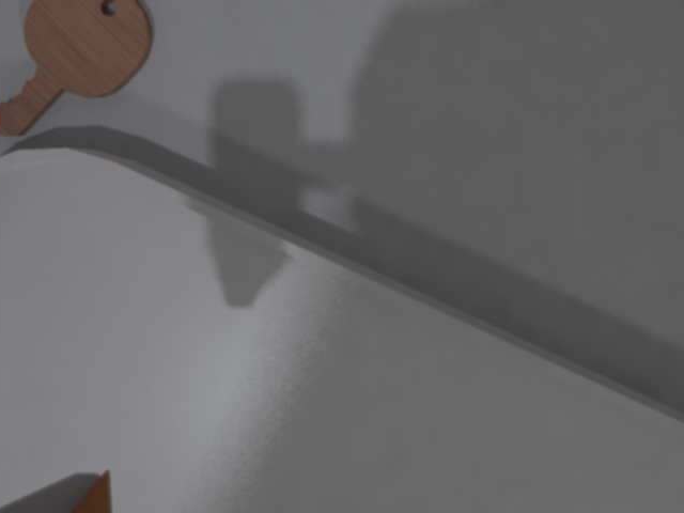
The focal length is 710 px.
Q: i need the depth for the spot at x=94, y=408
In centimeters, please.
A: approximately 18cm
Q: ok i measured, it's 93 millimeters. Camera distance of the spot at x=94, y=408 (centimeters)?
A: 9.3cm
